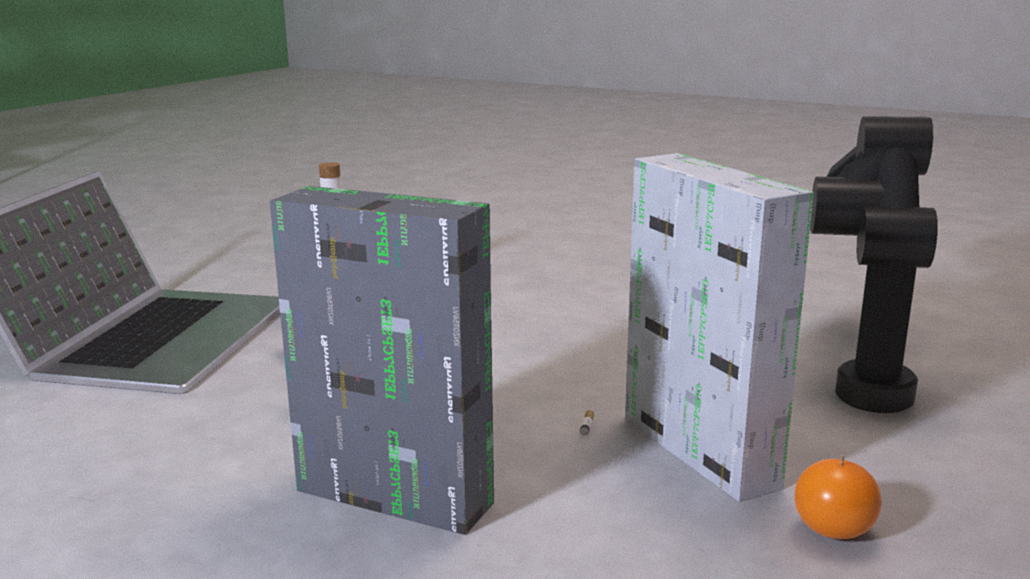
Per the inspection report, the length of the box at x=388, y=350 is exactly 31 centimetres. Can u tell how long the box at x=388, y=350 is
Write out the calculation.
Actual span = 31.0 cm (your figure)
So the length is 31.0 cm.
